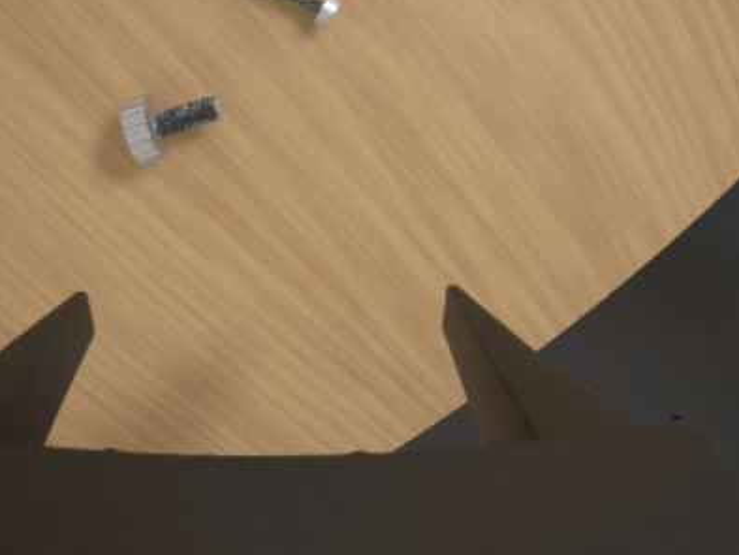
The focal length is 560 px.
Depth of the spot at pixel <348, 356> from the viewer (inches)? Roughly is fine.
10
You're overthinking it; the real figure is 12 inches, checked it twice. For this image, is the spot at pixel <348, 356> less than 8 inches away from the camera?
no
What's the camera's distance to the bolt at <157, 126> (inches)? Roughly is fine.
9
